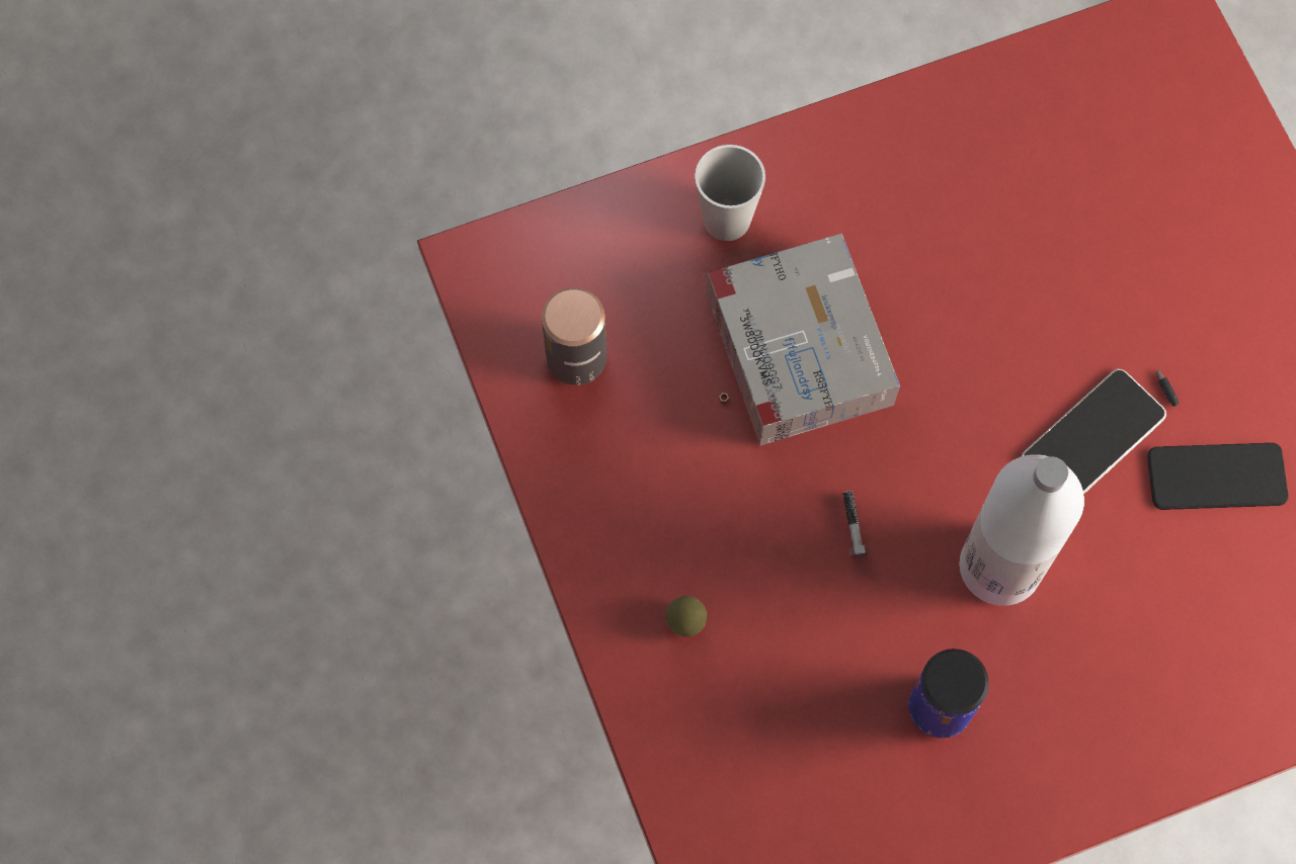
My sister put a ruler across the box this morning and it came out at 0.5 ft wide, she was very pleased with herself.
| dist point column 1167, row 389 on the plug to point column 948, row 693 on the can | 1.4 ft. |
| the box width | 0.5 ft. |
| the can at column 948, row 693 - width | 0.2 ft. |
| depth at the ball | 7 ft. |
